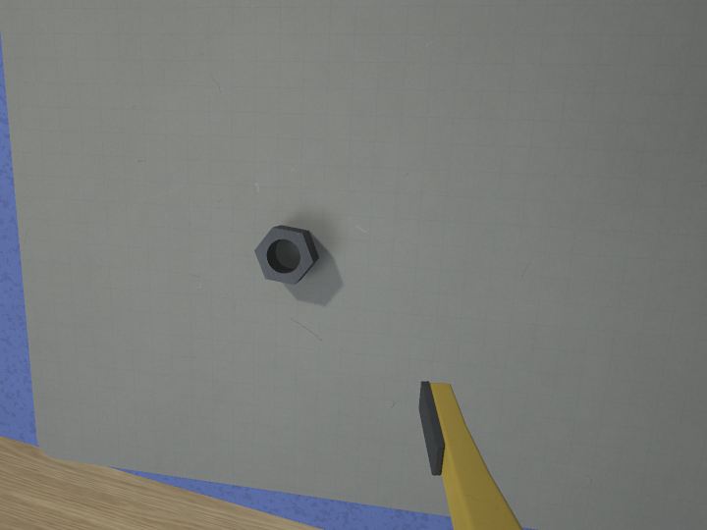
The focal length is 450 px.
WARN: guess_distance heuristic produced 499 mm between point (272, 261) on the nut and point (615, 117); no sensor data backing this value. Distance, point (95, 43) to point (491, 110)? 197 mm
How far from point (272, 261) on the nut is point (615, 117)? 169 mm
